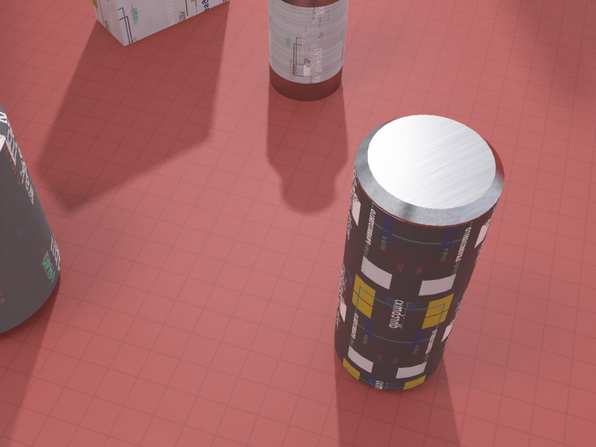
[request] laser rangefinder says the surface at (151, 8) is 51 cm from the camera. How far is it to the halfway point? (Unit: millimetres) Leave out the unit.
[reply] 255
